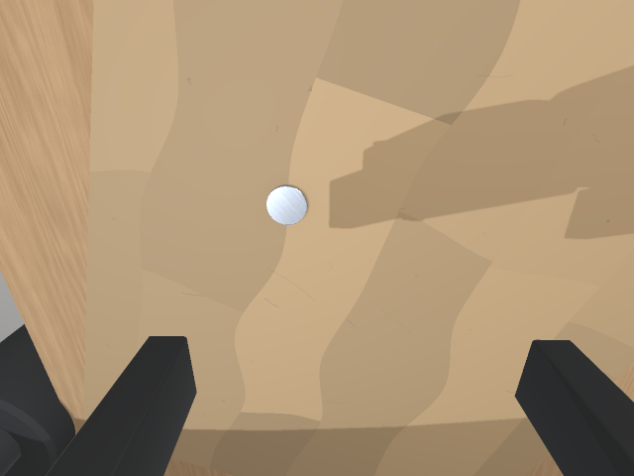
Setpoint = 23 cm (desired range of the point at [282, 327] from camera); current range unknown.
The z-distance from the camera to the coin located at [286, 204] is 16.4 cm.
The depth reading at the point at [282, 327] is 19.7 cm.
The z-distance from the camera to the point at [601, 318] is 17.8 cm.
